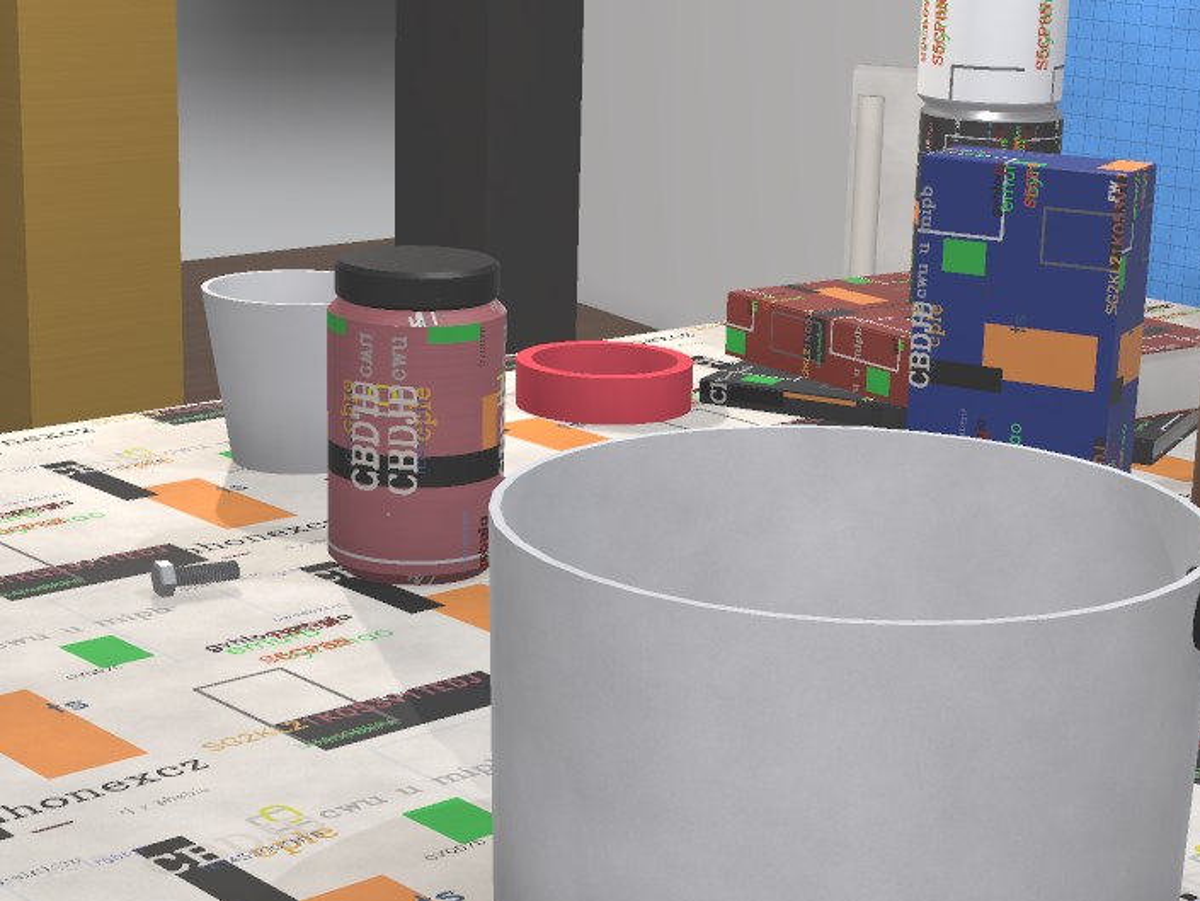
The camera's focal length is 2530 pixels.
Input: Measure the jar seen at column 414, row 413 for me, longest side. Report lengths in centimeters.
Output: 13.4 cm
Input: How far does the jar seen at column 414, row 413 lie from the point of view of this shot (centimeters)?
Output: 97.4 cm
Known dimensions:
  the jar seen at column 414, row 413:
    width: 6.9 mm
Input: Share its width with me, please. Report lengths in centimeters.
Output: I think there's been a mix-up: it looks like 6.9 cm, not 6.9 mm.
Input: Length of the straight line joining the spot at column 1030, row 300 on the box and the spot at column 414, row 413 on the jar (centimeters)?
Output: 26 cm
